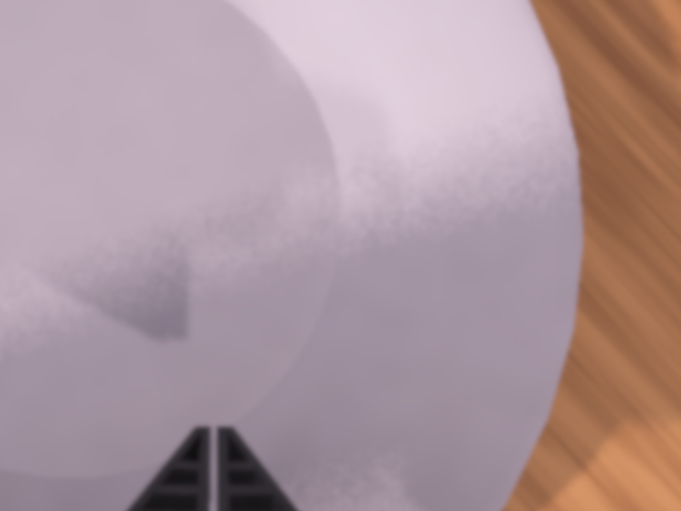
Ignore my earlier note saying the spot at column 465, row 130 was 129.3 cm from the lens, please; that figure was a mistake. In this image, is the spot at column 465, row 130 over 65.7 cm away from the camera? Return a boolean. False
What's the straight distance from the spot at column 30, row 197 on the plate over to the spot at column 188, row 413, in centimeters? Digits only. 5.9
